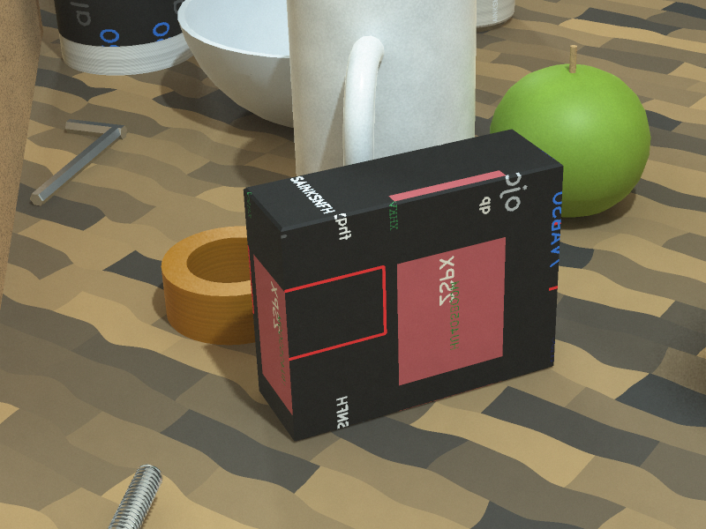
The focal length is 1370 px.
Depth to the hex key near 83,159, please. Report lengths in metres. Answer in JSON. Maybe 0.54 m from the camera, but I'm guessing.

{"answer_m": 0.578}

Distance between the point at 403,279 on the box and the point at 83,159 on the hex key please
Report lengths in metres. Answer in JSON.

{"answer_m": 0.227}

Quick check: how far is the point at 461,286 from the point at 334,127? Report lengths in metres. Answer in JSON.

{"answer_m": 0.094}

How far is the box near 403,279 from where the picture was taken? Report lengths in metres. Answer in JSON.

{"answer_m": 0.397}

